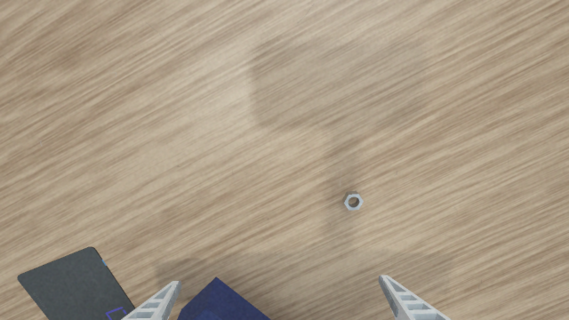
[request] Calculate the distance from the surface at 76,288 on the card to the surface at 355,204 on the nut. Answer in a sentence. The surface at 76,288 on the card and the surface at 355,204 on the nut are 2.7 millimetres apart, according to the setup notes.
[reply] I think there's been a mix-up: it looks like 178 millimetres, not 2.7 millimetres.
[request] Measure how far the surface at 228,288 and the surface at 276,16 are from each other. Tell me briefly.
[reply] ~158 millimetres
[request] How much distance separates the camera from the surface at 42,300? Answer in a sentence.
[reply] I'd say 173 millimetres.
